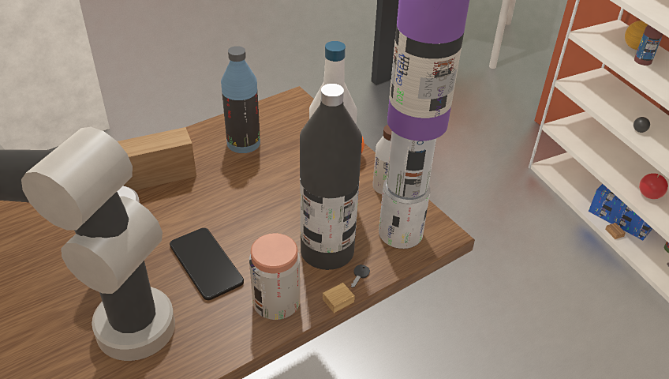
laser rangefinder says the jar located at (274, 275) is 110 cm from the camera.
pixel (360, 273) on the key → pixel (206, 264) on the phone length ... 28 cm
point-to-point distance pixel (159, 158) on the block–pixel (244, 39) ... 204.3 cm
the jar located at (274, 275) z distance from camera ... 110 cm
